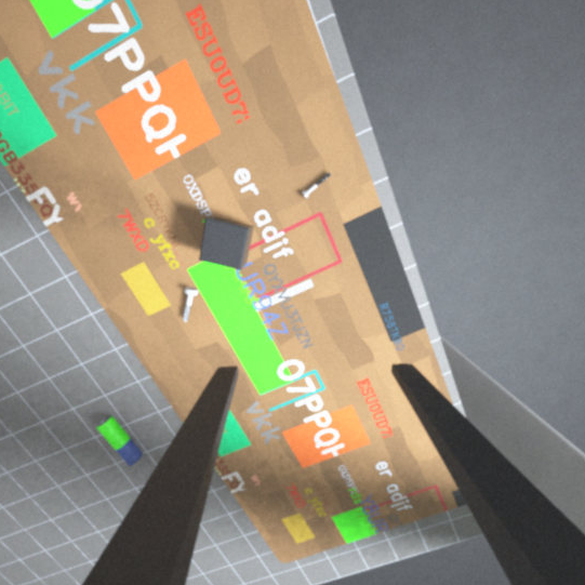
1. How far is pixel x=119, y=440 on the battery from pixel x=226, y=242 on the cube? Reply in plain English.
That's roughly 0.217 metres.
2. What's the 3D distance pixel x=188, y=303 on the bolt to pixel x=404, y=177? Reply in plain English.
Close to 0.866 metres.
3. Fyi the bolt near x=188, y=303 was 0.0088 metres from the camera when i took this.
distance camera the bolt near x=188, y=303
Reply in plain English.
Roughly 0.223 metres. The 0.0088 metres figure must have the wrong number or unit.
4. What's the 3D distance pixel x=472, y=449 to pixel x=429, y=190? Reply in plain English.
About 0.977 metres, straight-line.
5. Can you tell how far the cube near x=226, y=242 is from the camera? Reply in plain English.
Looks like 0.187 metres.
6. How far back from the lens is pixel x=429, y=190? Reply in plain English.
I'd say 0.885 metres.
